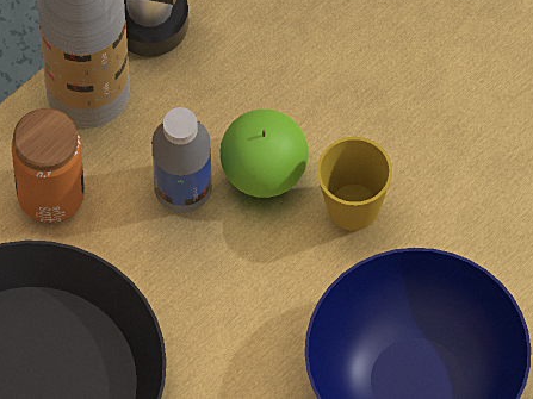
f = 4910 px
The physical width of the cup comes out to 6 centimeters.
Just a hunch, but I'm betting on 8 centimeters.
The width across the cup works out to 6 centimeters.
